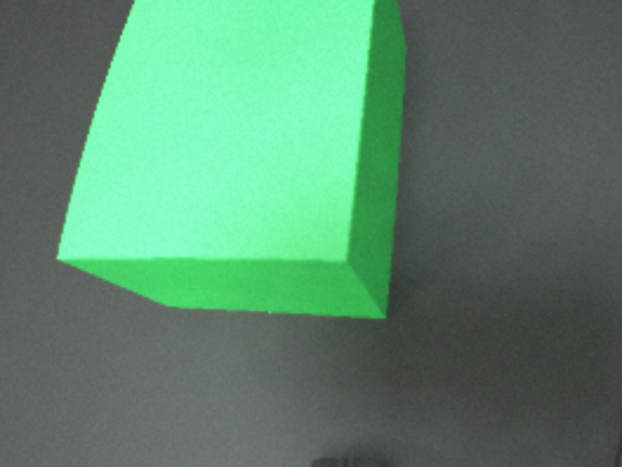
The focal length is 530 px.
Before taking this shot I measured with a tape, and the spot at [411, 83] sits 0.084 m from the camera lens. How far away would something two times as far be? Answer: 0.168 m
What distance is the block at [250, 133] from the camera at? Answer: 0.056 m
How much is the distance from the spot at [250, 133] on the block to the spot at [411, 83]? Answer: 0.039 m
